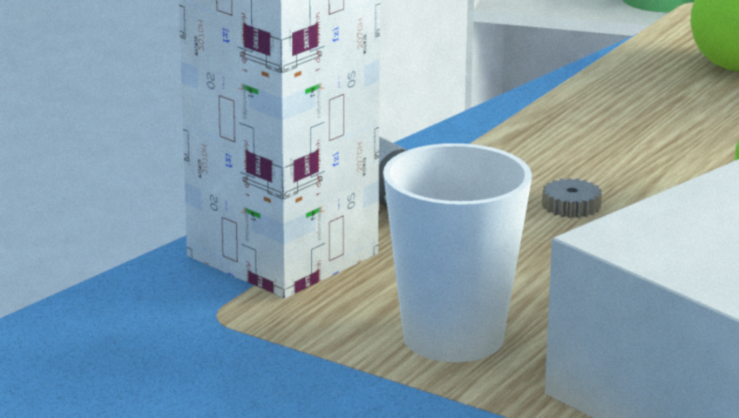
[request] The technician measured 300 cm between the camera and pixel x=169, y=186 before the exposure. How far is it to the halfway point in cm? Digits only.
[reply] 150
